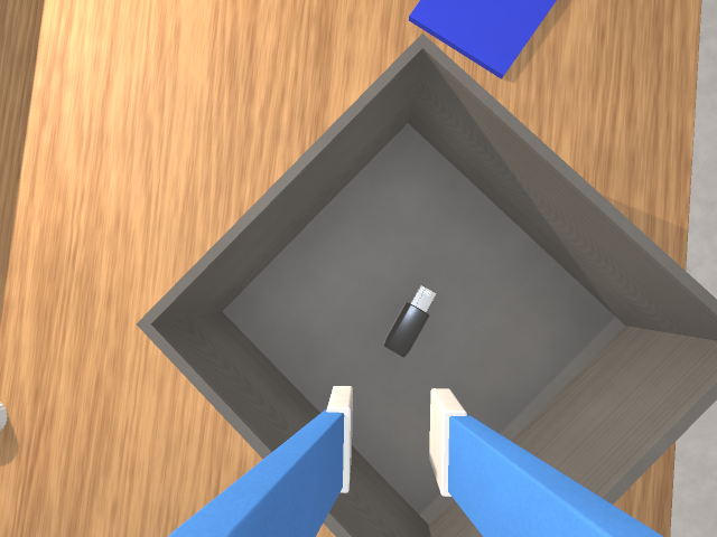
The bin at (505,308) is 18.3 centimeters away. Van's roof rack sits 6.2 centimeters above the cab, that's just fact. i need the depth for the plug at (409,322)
17.4 centimeters.
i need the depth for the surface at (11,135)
20.4 centimeters.
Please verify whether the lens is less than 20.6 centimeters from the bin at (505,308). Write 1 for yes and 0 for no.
1
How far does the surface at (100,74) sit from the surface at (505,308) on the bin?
26.5 centimeters.
